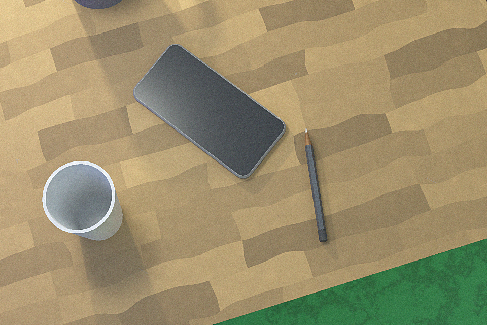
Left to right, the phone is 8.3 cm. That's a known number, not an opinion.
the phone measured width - 8.3 cm
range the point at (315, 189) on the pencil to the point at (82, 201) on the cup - 26.4 cm
